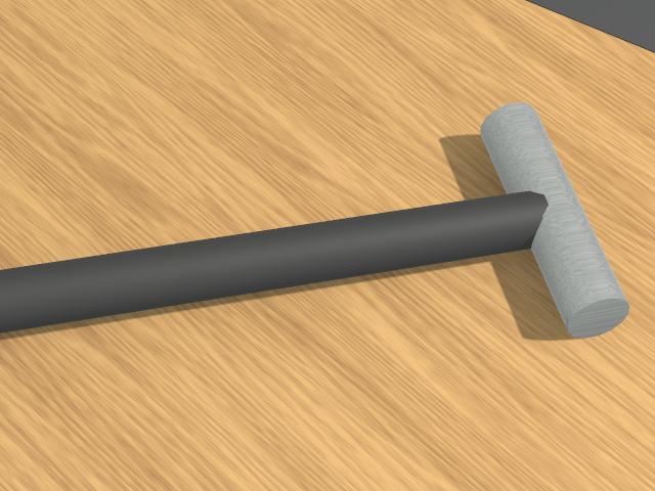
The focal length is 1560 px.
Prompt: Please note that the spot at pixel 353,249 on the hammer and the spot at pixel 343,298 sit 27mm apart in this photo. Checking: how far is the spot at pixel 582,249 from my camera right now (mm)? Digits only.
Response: 718

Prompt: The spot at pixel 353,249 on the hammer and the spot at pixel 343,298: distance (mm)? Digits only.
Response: 27

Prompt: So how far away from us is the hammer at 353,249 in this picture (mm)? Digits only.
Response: 709

